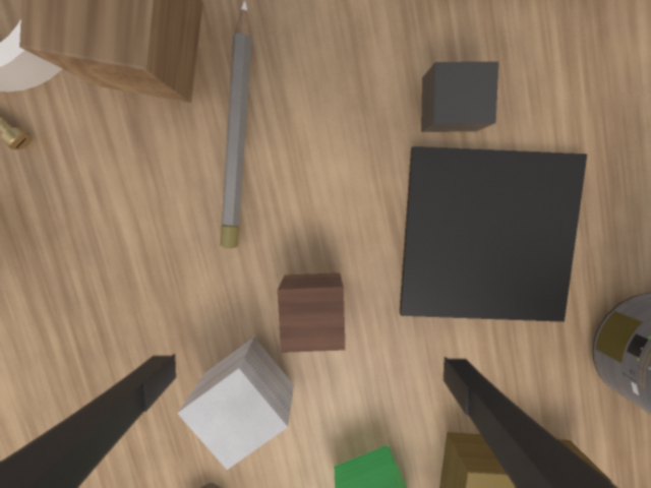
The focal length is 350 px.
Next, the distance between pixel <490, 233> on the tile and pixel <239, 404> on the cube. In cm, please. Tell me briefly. approx 16.2 cm
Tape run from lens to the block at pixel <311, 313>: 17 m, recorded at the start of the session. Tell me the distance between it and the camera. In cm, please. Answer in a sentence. About 17.2 cm, going by the photo. Is 17 m a typo?
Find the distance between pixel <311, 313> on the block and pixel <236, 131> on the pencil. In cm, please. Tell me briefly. About 10.3 cm.
